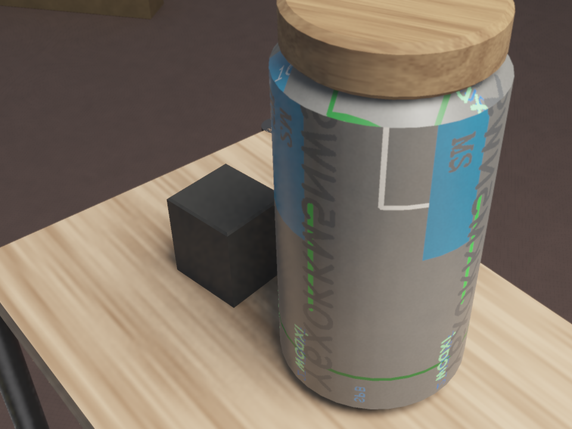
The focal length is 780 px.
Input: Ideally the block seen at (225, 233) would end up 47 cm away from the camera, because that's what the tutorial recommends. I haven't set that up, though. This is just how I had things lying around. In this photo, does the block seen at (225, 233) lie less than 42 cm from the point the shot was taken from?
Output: yes
